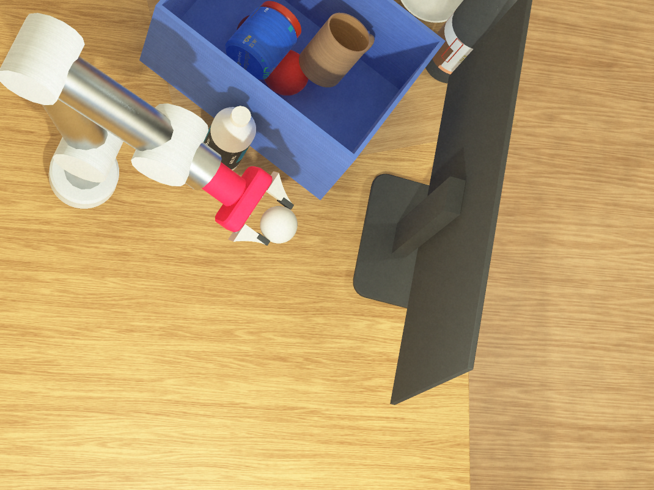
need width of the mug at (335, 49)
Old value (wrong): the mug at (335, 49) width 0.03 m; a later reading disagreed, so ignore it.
Approximately 0.08 m.
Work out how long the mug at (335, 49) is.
Approximately 0.13 m.
